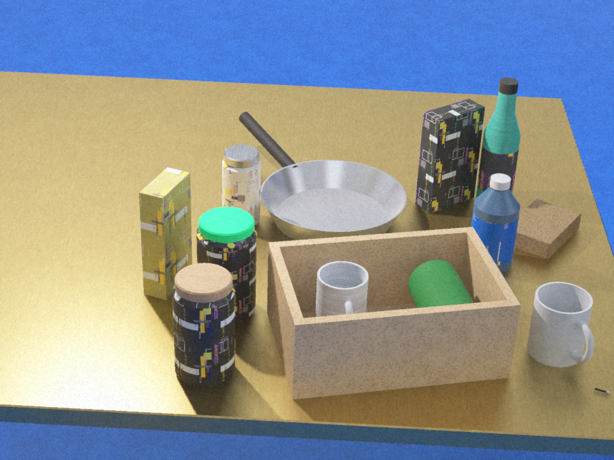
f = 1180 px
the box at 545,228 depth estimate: 189 centimetres
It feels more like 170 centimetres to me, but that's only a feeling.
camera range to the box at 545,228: 189 centimetres
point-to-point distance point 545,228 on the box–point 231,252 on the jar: 56 centimetres
